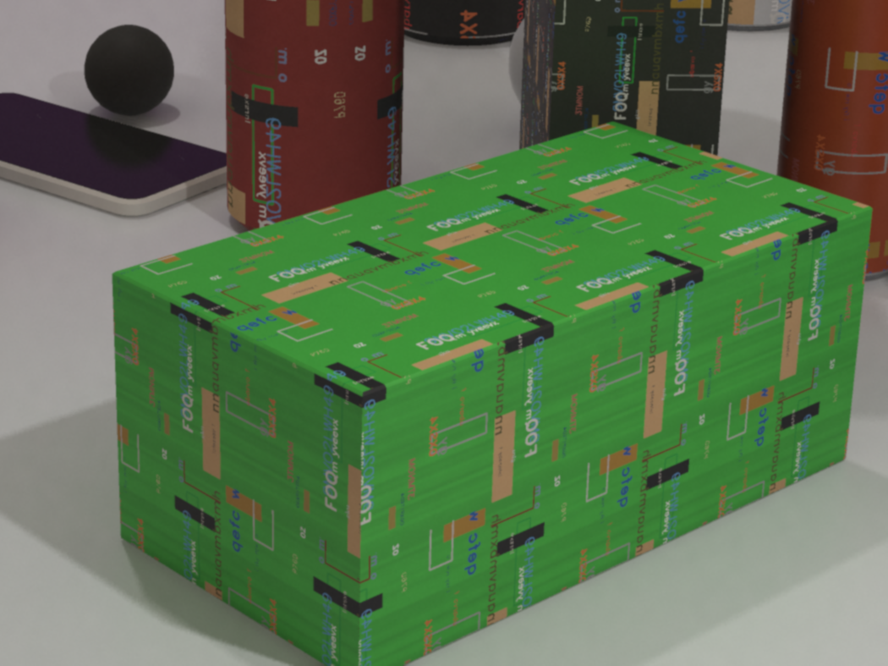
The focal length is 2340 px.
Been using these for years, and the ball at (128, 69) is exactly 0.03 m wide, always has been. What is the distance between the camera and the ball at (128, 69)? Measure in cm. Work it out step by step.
Real size = 3.0 cm (given)
Edges: (84, 70), (173, 70)
Size in the image = 173 - 84 = 89 px
Distance from the camera = focal length * real size / size in the image = 2340 * 3.0 / 89 = 78.9 cm
